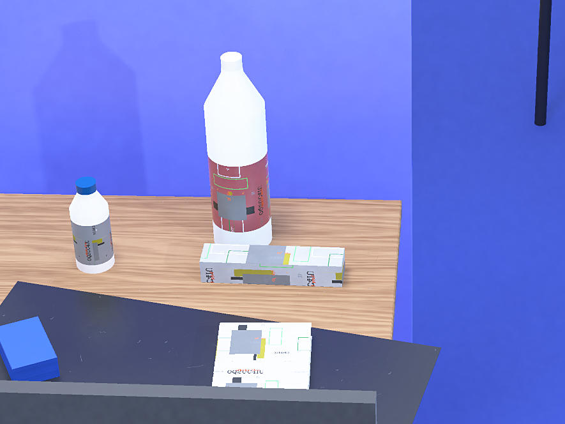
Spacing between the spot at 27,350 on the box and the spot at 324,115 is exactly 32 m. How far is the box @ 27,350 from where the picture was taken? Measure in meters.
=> 2.43 m.
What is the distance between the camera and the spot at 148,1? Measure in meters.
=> 2.78 m.
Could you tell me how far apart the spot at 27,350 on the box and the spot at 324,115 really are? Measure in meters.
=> Roughly 0.69 m. The 32 m figure must have the wrong number or unit.
